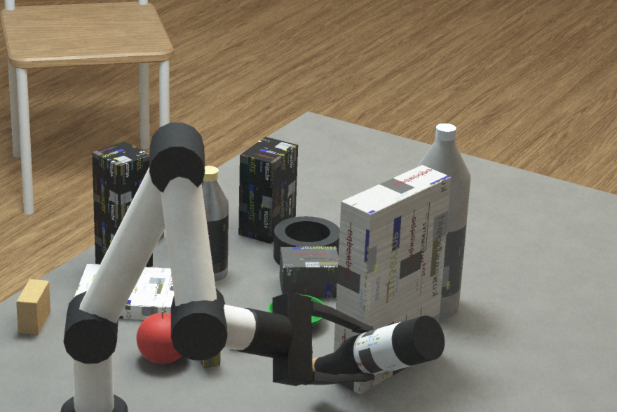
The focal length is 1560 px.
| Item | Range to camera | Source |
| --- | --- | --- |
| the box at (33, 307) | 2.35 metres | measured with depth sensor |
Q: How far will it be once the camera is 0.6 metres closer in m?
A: 1.75 metres
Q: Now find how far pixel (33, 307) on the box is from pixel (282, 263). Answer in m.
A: ~0.4 metres
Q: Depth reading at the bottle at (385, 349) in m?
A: ~2.07 metres
